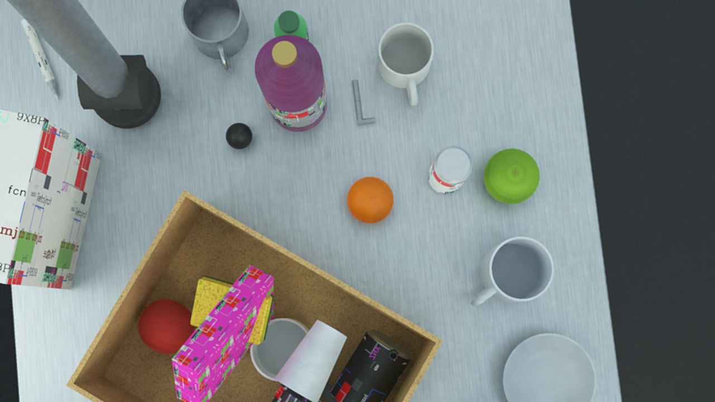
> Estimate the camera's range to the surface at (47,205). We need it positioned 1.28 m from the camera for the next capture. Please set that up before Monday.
Approx. 1.39 m.
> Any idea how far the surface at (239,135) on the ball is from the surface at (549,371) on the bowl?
Approx. 0.57 m.
